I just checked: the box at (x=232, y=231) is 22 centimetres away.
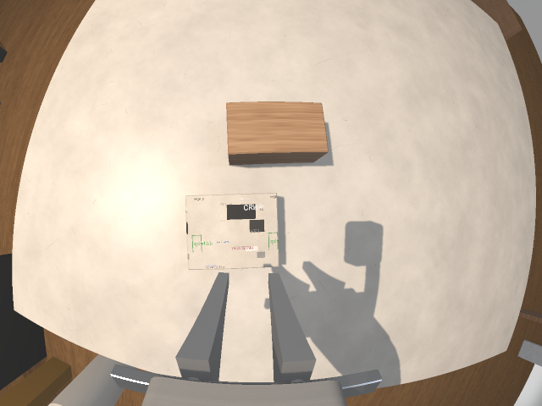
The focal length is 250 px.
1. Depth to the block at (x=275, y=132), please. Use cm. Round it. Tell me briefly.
21 centimetres from the camera.
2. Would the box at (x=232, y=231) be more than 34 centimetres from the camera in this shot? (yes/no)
no
